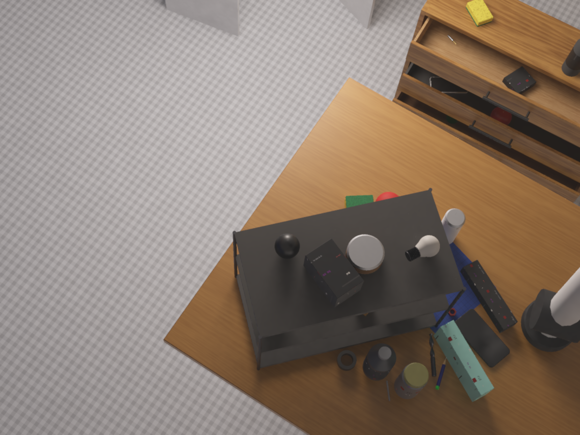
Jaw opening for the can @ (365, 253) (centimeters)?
~8 centimetres
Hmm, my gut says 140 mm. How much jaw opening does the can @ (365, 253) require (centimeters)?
~8 centimetres
